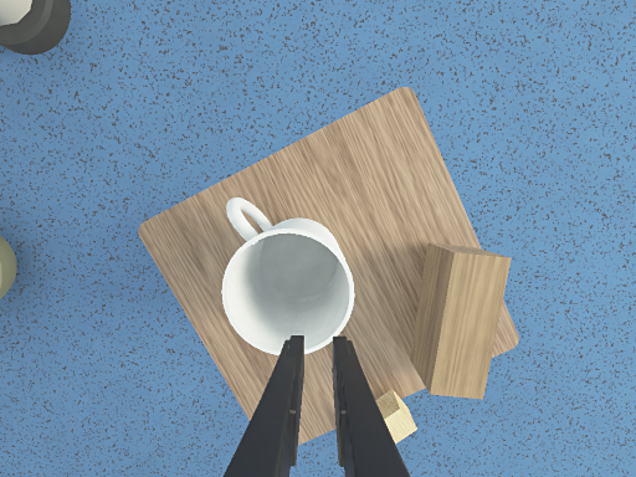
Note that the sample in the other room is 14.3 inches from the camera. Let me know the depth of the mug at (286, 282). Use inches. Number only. 11.5
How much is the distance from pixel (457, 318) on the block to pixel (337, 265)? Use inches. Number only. 4.8
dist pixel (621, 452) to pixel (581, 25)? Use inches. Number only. 18.9
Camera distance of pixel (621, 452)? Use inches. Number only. 12.8
